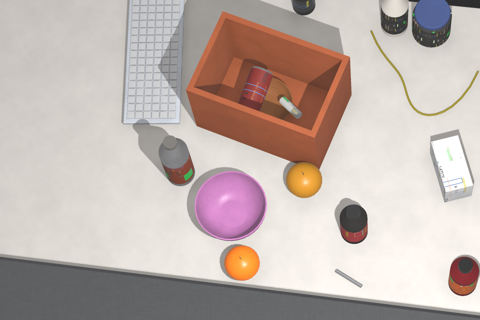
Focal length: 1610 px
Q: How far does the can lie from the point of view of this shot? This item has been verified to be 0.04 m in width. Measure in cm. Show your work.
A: Real size = 4.0 cm (given)
Opposite edges: (245, 83), (267, 92)
Size in the image = √((267 - 245)² + (92 - 83)²) = 24 px
Depth = focal length × real size / size in the image = 1610 × 4.0 / 24 = 268.3 cm
